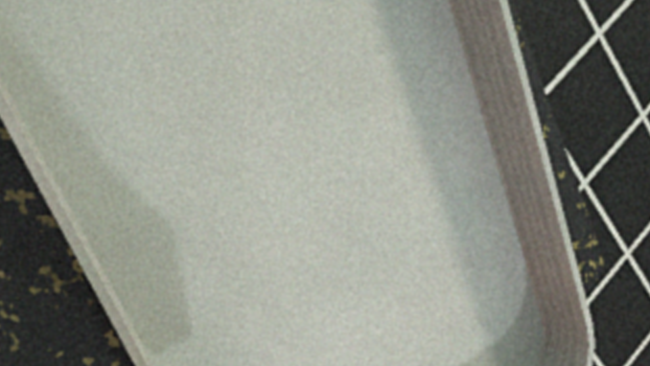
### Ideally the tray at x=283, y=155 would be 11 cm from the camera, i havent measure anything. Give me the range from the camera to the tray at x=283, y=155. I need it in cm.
approx. 13.7 cm

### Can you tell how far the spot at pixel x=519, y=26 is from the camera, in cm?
approx. 17.7 cm

